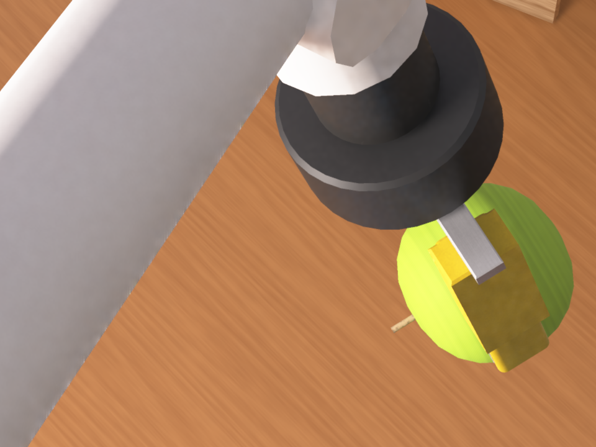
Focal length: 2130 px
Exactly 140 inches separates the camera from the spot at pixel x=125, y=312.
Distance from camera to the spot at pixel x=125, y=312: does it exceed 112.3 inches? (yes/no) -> Yes
